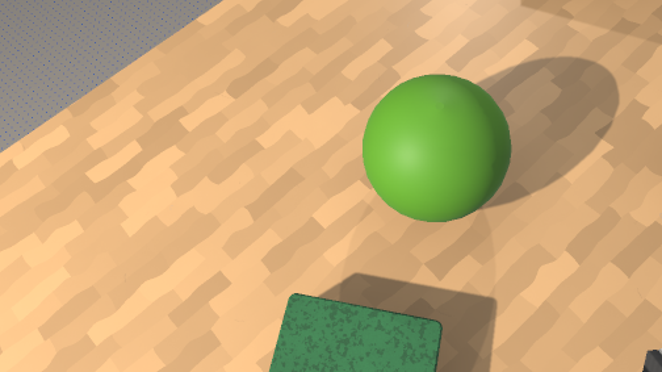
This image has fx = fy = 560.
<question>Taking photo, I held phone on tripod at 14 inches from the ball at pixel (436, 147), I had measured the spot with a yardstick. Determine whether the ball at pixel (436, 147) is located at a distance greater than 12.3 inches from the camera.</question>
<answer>yes</answer>
